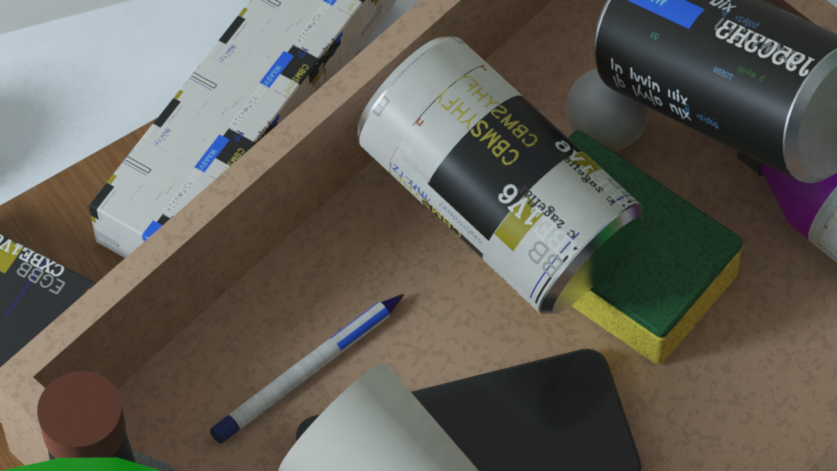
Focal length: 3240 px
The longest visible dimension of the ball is 4 centimeters.
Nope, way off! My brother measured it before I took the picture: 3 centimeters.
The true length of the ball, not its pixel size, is 3 centimeters.
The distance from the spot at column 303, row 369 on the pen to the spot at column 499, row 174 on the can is 11 centimeters.
